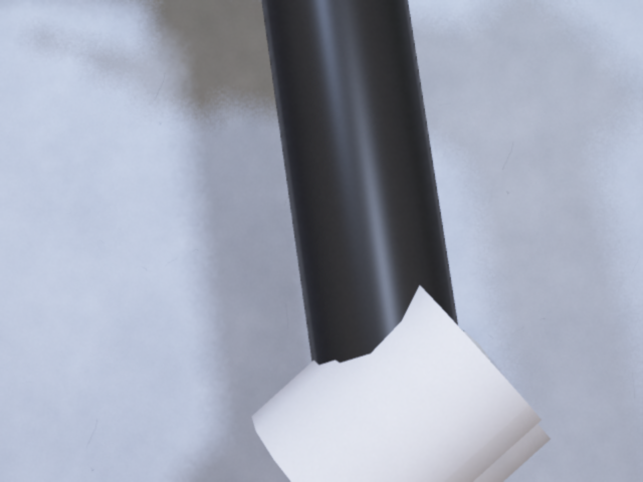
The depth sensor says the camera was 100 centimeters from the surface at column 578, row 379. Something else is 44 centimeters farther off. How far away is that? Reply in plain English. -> Going by the figure you gave, it's 144 centimeters.
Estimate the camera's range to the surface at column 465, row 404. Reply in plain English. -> The surface at column 465, row 404 is at a depth of 54.8 centimeters.
